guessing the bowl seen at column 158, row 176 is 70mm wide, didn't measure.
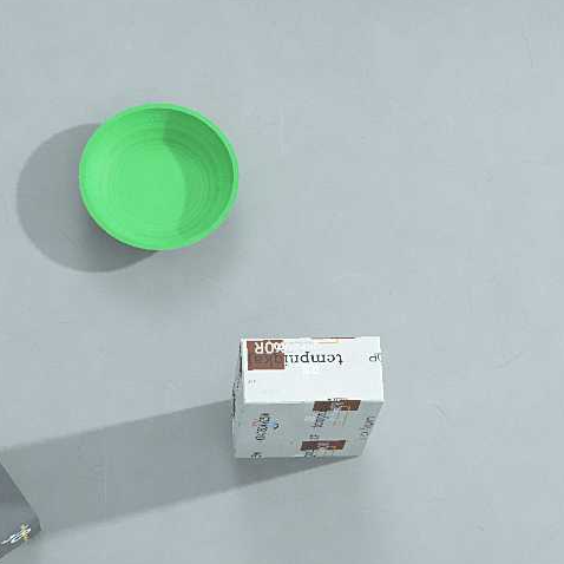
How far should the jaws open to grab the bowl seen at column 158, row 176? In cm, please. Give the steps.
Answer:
Distance ≈ 101.2 cm
Edge pixels: (79, 176), (238, 176)
Span in the image = 238 − 79 = 159 px
Focal length ≈ 1900 px
Physical span = distance × span in the image / focal length = 101.2 × 159 / 1900 = 8.5 cm
